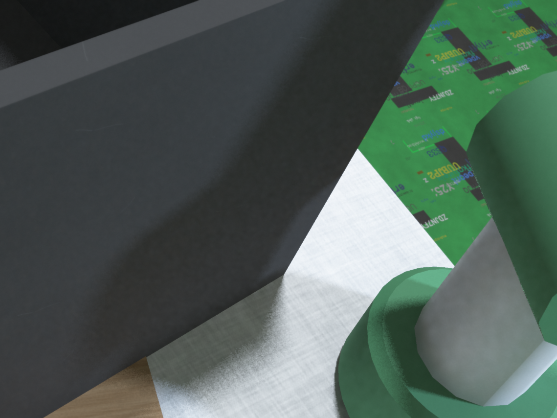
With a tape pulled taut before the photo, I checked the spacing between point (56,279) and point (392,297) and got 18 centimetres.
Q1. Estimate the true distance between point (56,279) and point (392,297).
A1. 18 centimetres

